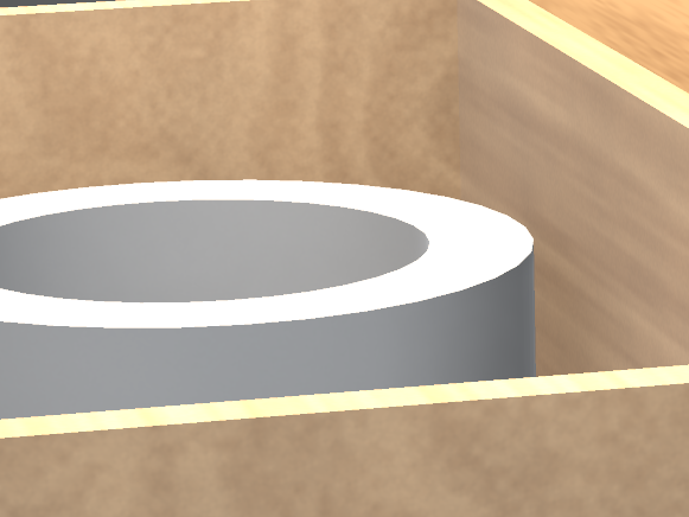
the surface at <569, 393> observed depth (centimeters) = 49
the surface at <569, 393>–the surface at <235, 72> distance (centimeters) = 28
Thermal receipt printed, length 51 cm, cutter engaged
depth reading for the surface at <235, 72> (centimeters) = 77
